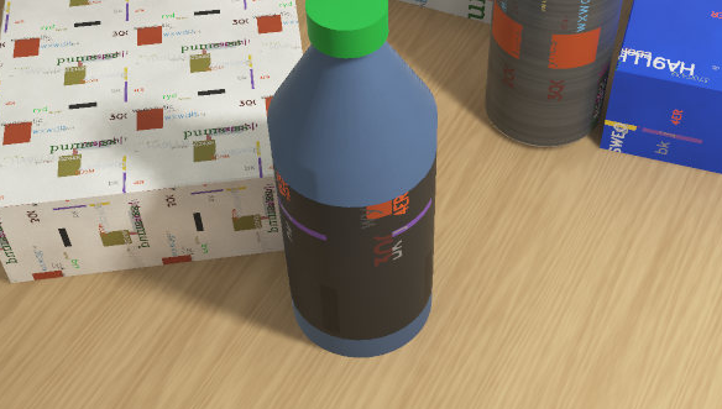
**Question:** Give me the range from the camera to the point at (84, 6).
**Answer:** 59.3 cm

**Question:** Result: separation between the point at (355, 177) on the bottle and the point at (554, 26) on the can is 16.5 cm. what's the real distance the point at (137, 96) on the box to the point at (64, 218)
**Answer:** 7.3 cm

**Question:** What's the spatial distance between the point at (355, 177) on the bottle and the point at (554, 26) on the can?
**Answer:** 16.5 cm

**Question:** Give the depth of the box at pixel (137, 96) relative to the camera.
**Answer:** 54.1 cm

